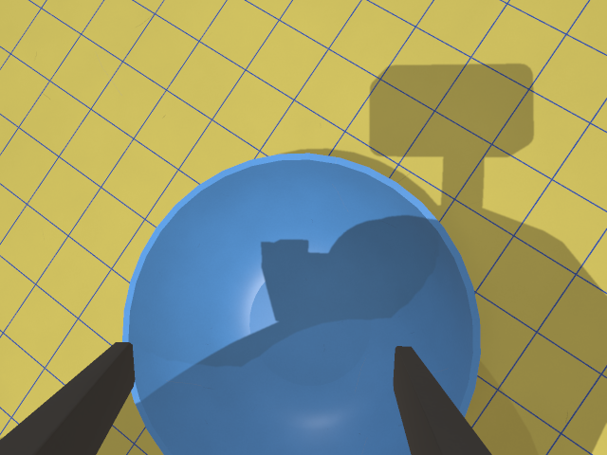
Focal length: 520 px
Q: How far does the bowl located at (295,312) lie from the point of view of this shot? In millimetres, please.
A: 275 mm.
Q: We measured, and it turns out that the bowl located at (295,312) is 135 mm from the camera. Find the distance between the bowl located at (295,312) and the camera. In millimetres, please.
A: 135 mm.
